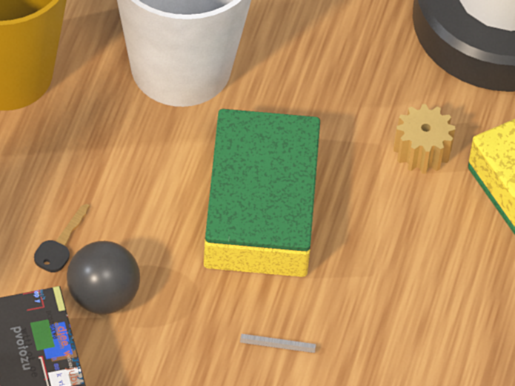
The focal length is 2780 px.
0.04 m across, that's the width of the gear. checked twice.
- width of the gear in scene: 0.04 m
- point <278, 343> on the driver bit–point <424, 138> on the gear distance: 0.19 m
